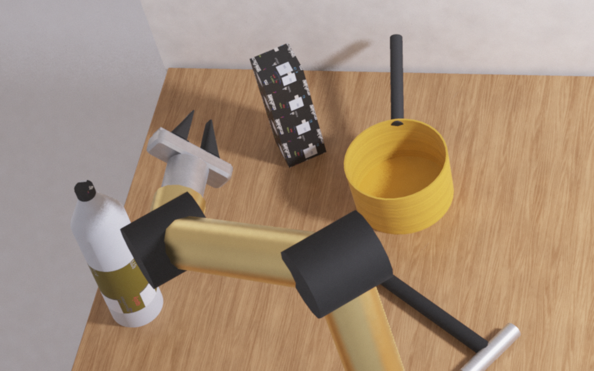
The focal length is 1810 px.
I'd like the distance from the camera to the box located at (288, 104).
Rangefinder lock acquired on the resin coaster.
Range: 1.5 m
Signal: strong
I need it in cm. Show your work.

Physical span ≈ 7.8 cm
Opposite edges: (266, 112), (311, 98)
Apparent span = sqrt((311 - 266)^2 + (112 - 98)^2) = 47 px
Depth = focal length * physical span / apparent span = 1810 * 7.8 / 47 = 300.4 cm
